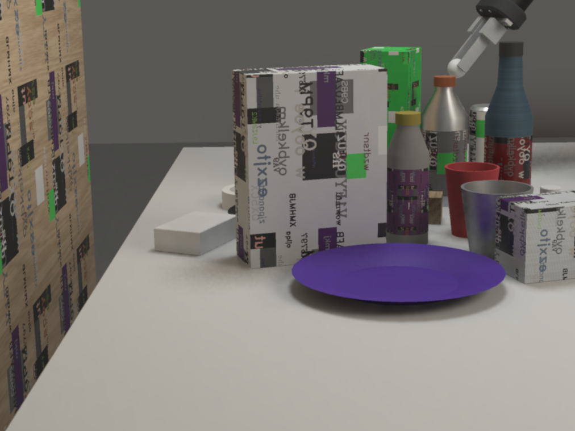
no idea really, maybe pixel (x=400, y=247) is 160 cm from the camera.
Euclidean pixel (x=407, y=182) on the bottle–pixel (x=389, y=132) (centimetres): 27.4
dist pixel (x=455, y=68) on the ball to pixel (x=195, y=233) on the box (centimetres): 58.5
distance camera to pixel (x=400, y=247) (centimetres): 123.4
